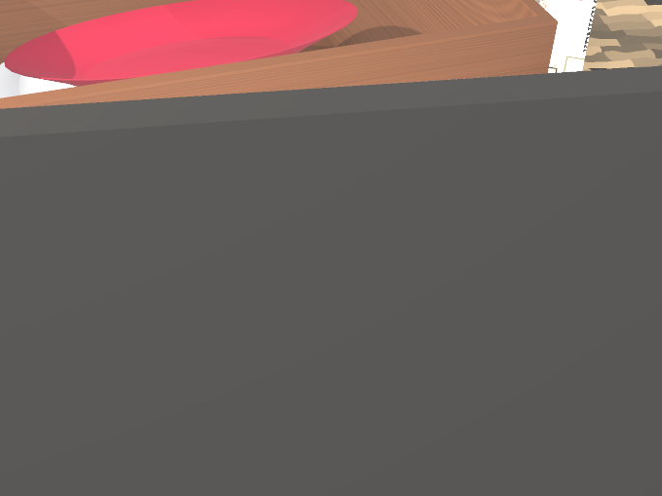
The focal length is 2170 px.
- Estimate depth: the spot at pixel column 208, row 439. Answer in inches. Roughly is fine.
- 38 inches
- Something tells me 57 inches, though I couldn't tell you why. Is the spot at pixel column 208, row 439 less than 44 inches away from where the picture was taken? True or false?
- True
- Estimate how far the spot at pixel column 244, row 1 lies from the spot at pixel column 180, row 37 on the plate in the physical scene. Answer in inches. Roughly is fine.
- 2 inches
